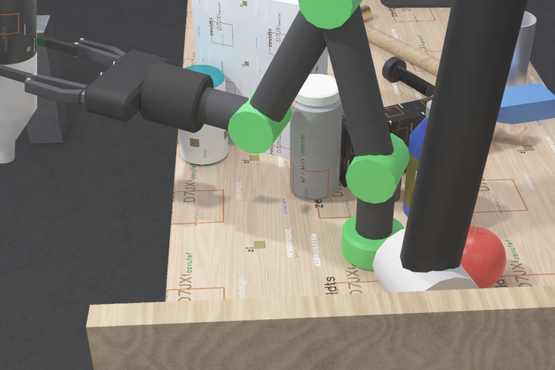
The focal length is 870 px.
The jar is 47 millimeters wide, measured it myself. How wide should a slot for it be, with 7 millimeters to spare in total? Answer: 54 millimeters
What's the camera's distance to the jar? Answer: Roughly 806 millimeters
